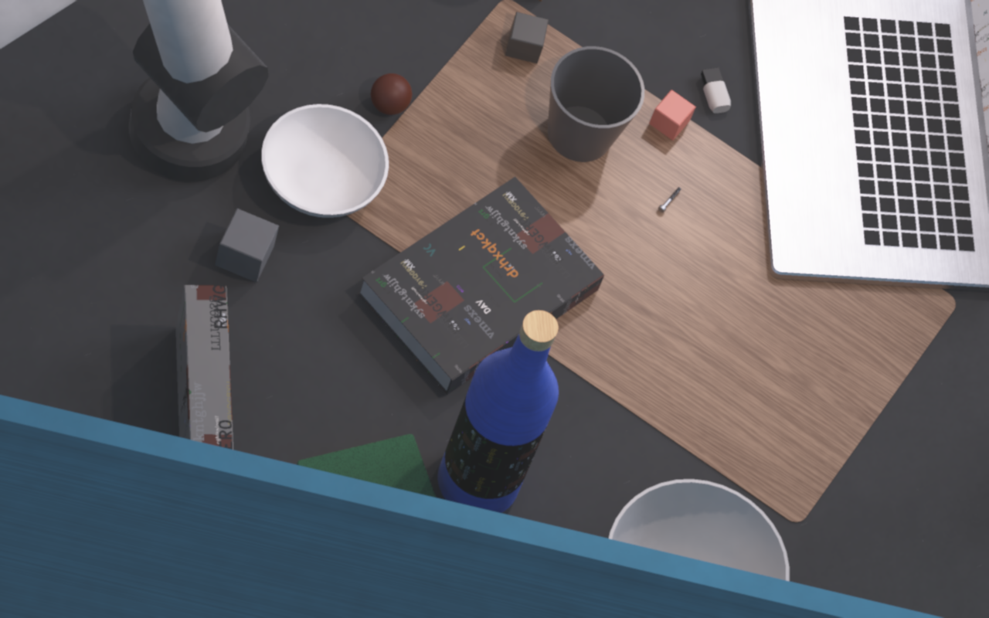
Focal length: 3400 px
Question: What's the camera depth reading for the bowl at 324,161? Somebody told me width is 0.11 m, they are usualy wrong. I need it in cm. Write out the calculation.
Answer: Physical size ≈ 11.9 cm
Edge pixels: (262, 161), (388, 161)
Size in pixels = 388 − 262 = 126 px
Distance = focal length × physical size / size in pixels = 3400 × 11.9 / 126 = 321.1 cm
